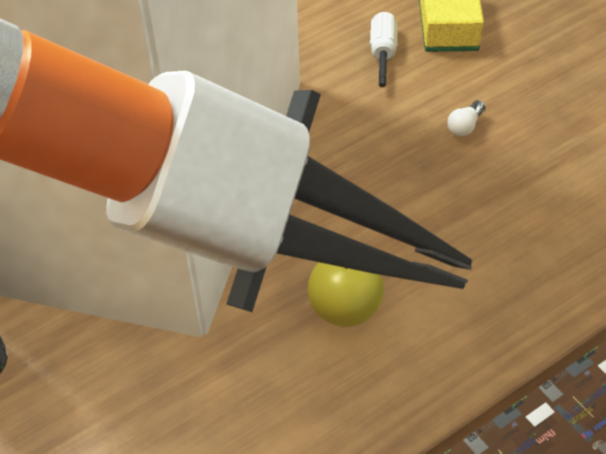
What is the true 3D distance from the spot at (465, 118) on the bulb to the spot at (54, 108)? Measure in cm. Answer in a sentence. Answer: It's about 64.2 cm.
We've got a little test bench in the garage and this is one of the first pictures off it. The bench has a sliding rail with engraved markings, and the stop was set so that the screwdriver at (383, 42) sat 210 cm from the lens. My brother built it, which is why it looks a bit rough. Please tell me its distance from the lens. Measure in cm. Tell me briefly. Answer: 210 cm from the camera.
